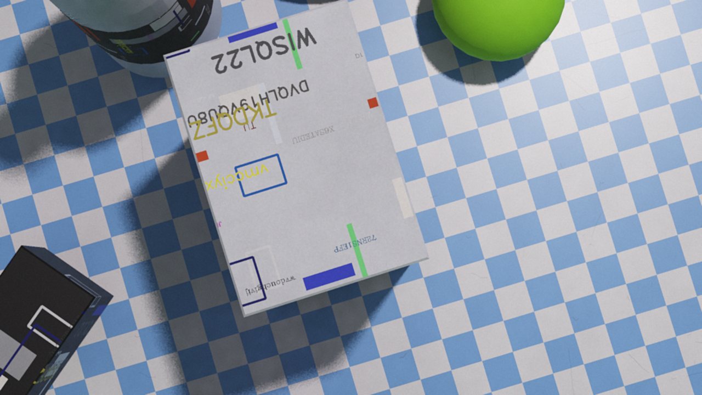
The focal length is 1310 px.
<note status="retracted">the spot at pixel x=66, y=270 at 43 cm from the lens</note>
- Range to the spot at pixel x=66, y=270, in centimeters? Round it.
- around 59 cm
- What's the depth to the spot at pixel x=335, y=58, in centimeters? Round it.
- around 46 cm
